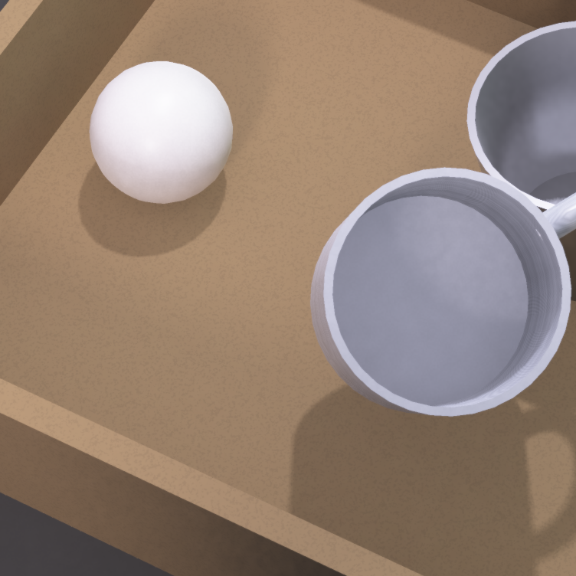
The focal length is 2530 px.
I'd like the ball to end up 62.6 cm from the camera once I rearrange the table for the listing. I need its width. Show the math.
Distance ≈ 99.8 cm
Edges: (90, 132), (232, 132)
Apparent size = 232 − 90 = 142 px
Physical size = distance × apparent size ÷ focal length = 99.8 × 142 ÷ 2530 = 5.6 cm
